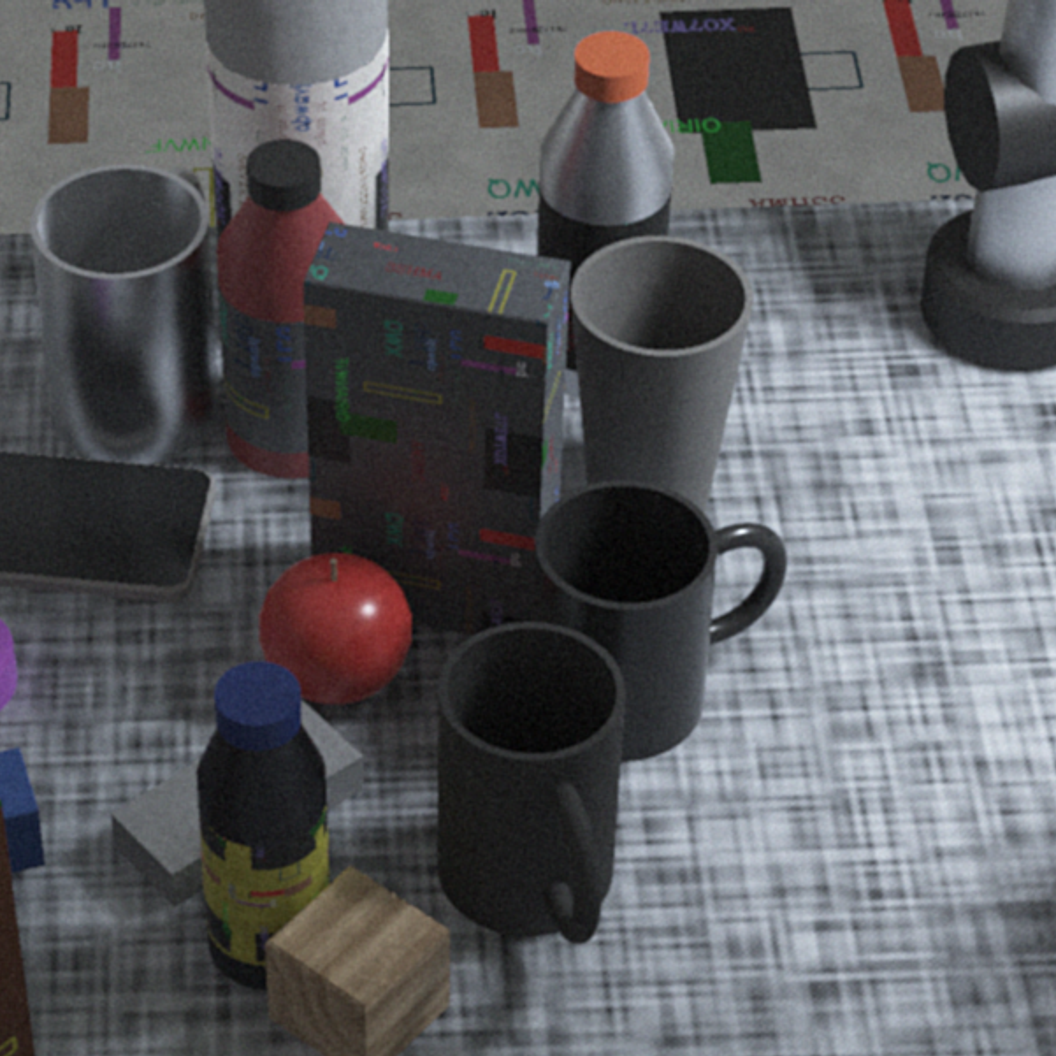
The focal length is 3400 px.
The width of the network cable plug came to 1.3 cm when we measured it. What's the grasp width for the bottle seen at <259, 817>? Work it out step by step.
Distance ≈ 120.0 cm
Edge pixels: (198, 827), (326, 822)
Size in pixels = √((326 − 198)² + (827 − 822)²) = 128 px
Physical size = distance × size in pixels ÷ focal length = 120.0 × 128 ÷ 3400 = 4.5 cm
